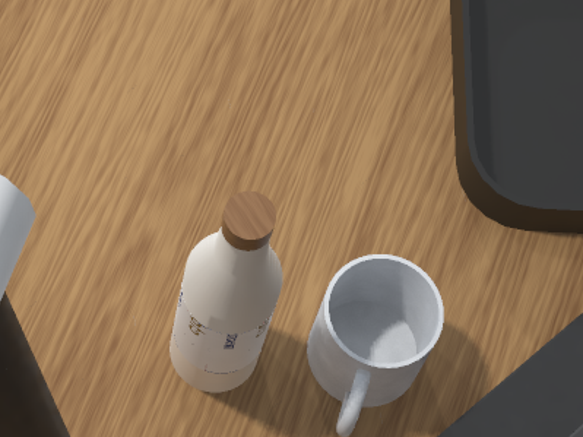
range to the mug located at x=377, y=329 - 131.5 centimeters.
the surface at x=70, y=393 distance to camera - 127.4 centimeters.
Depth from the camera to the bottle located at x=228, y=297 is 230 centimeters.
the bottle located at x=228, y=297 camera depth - 230 centimeters.
